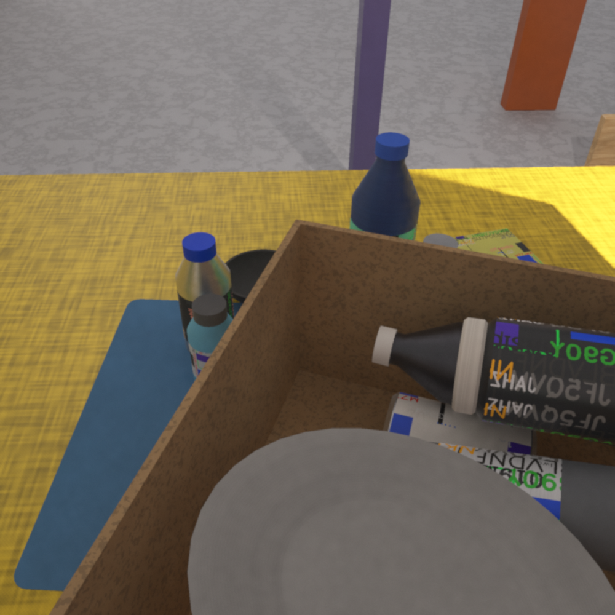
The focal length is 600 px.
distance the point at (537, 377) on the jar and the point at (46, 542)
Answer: 372 mm.
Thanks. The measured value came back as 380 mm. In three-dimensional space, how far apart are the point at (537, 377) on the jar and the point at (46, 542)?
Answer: 380 mm.
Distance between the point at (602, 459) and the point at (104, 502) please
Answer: 425 mm.
